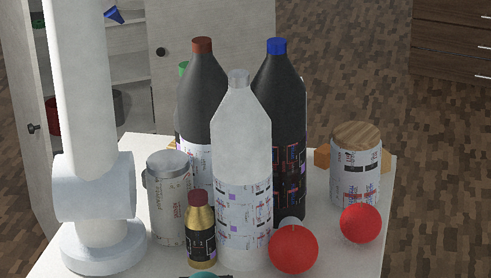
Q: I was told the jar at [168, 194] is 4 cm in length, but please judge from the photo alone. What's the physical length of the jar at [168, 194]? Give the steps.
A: Depth ≈ 137.9 cm
Opposite edges: (166, 149), (176, 245)
Apparent size = √((176 - 166)² + (245 - 149)²) = 97 px
Focal length ≈ 880 px
Actual size = depth × apparent size / focal length = 137.9 × 97 / 880 = 15.2 cm
